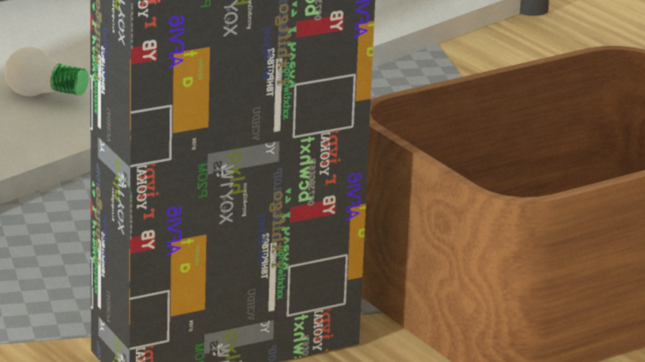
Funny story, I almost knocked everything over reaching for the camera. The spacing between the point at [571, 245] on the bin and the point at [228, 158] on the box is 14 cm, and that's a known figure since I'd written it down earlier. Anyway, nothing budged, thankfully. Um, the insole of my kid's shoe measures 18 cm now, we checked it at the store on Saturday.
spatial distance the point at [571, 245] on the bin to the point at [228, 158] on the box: 14 cm
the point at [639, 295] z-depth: 104 cm
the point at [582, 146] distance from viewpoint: 115 cm
